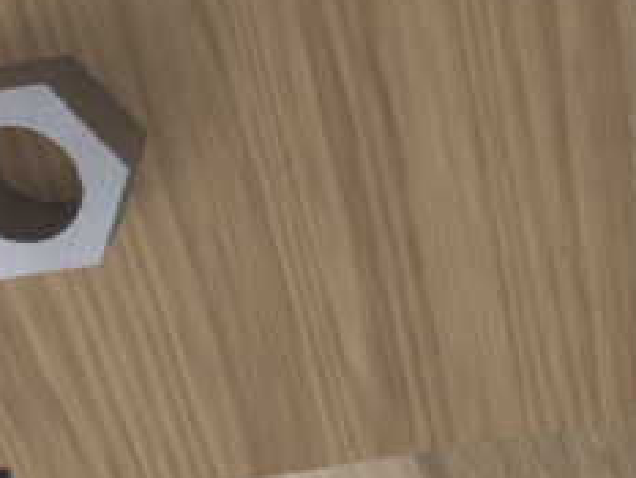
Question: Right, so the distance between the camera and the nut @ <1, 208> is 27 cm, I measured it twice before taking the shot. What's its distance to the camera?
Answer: 27 cm.

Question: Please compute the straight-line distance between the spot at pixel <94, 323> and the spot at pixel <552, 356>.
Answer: 12 cm.

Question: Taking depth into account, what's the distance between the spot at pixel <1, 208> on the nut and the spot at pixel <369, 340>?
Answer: 10 cm.

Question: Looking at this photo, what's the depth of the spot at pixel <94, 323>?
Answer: 30 cm.

